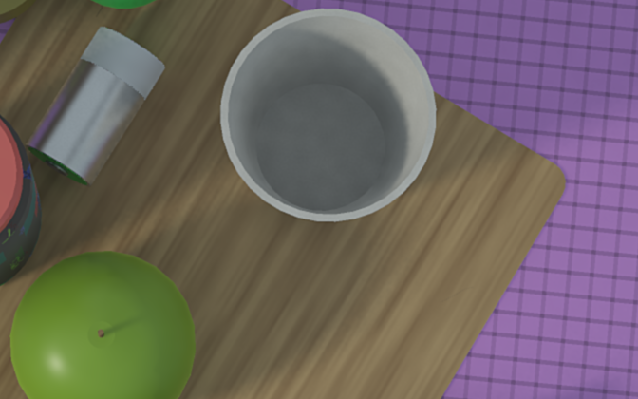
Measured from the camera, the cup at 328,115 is 1.5 metres away.
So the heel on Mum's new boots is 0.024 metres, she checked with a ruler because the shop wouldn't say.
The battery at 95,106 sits 1.5 metres from the camera.
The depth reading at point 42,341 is 1.4 metres.
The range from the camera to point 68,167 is 1.5 metres.
